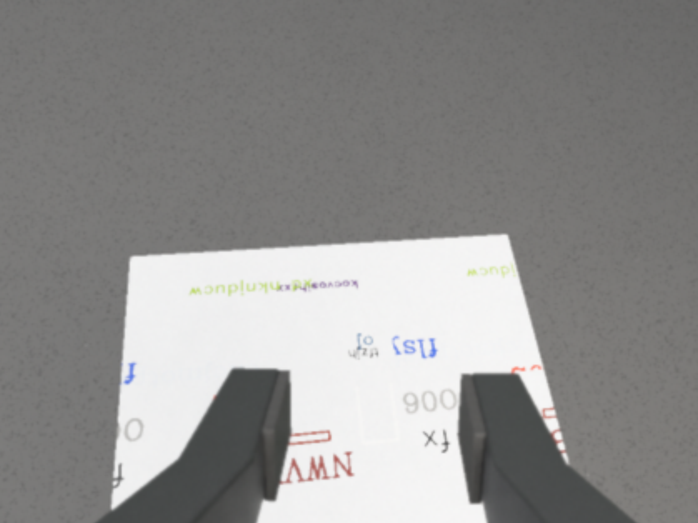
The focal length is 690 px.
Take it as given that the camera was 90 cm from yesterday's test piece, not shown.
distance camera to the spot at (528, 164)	42.9 cm
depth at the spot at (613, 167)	43.2 cm
